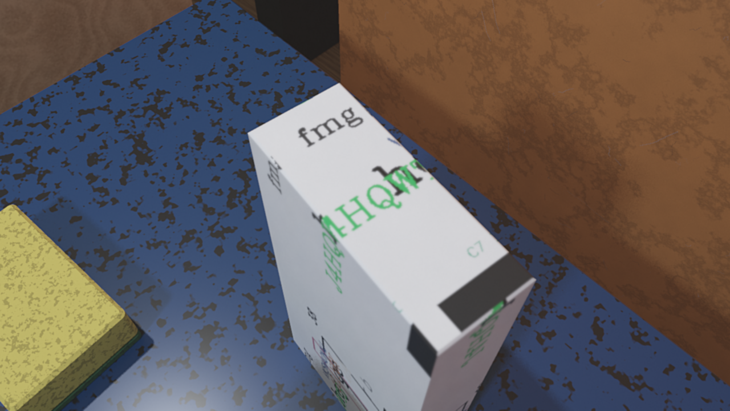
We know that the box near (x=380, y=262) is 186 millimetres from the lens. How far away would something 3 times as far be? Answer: 558 millimetres.
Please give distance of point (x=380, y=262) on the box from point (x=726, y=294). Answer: 448 millimetres.
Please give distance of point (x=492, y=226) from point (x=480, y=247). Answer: 228 millimetres.
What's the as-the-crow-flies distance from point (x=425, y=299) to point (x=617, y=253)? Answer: 467 millimetres.
